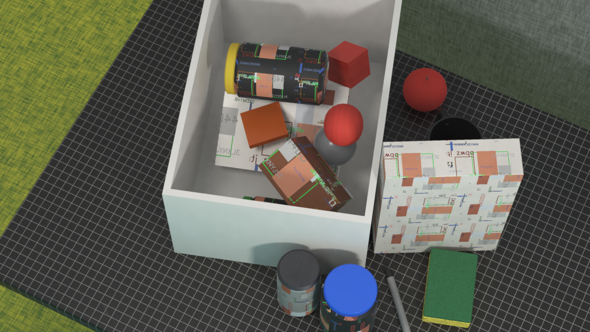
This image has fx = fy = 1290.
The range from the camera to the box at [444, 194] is 184cm.
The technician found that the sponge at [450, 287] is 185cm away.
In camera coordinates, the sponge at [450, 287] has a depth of 185cm.
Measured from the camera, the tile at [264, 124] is 187cm away.
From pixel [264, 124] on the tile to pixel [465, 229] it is 33cm.
